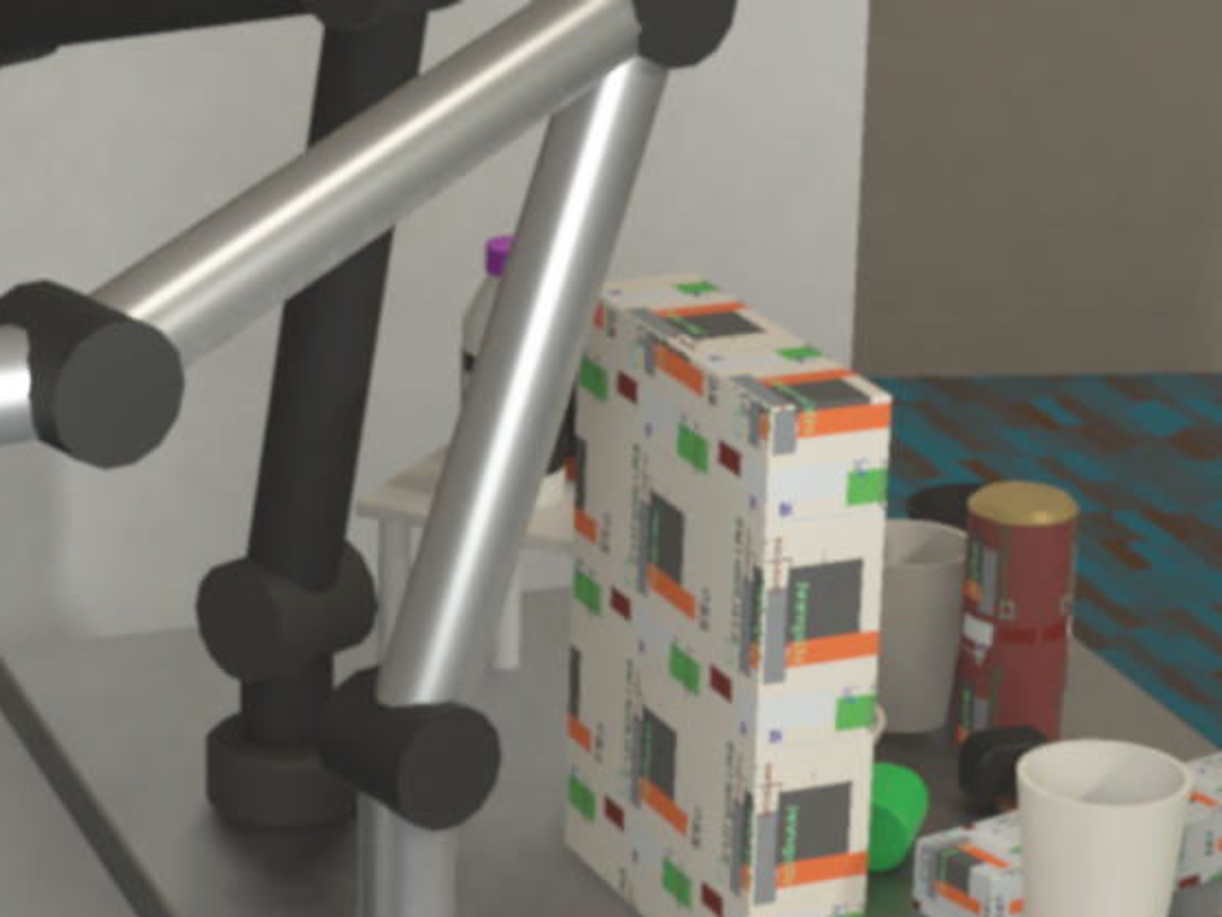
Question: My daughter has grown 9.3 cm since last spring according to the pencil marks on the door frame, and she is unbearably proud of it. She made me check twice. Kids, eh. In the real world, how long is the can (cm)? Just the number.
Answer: 12

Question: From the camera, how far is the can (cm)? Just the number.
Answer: 216

